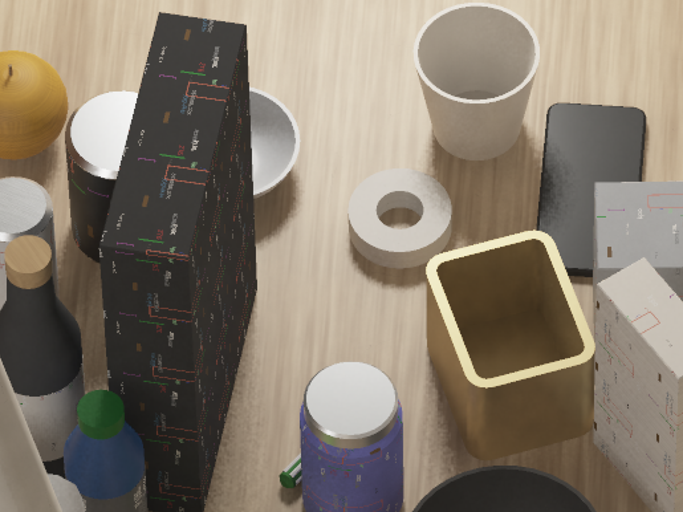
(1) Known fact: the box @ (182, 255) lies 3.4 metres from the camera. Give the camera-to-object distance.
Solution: 3.4 metres
